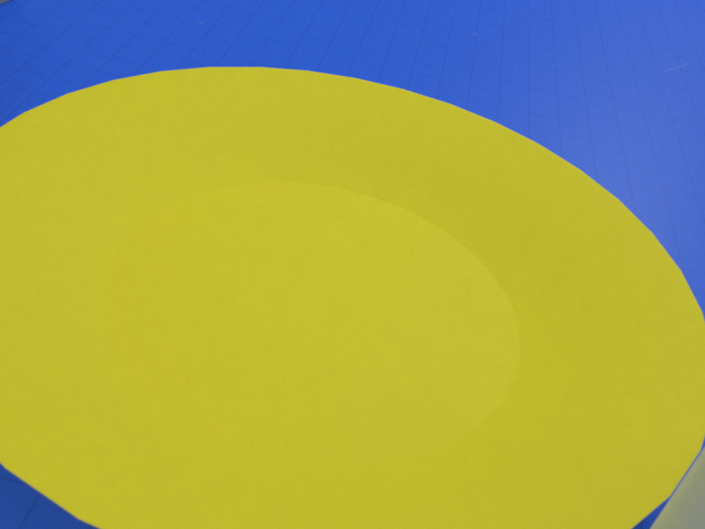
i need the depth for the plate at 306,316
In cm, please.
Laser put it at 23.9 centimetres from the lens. 23.9
